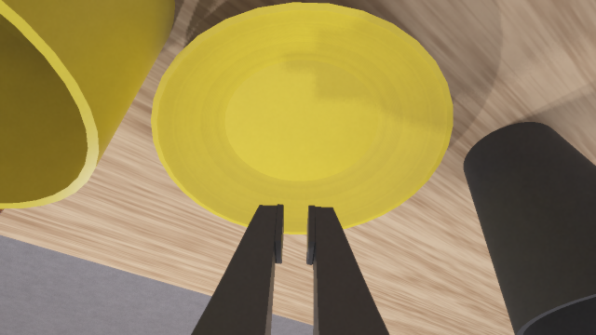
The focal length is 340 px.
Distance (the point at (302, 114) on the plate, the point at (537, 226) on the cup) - 0.134 m.
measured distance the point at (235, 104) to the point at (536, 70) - 0.169 m.
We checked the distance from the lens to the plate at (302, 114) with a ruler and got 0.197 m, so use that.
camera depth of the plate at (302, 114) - 0.197 m.
